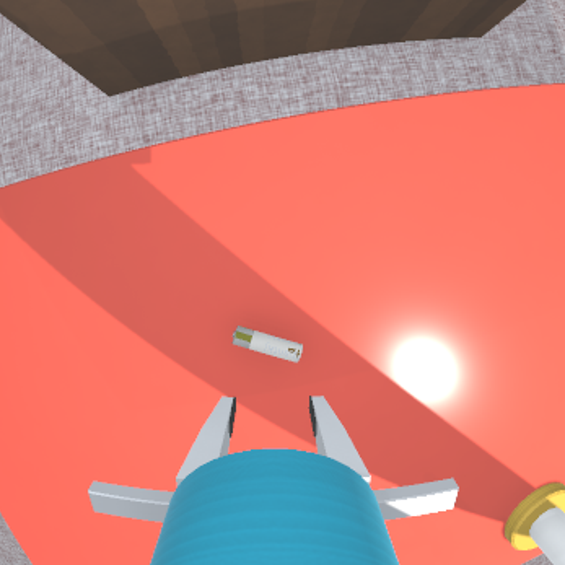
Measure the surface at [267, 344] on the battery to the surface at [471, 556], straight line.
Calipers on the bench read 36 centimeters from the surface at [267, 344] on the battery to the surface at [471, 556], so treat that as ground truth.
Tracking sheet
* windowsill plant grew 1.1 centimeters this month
36 centimeters.
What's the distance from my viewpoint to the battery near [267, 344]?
28.5 centimeters.
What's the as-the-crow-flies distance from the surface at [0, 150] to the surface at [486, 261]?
125.9 centimeters.
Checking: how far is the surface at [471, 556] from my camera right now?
35.4 centimeters.
